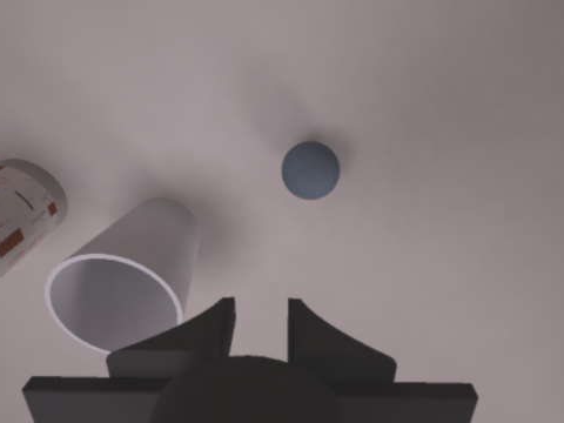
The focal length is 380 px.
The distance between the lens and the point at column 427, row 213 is 288 mm.
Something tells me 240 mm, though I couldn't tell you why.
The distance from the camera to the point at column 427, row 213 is 288 mm.
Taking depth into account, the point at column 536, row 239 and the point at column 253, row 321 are 249 mm apart.
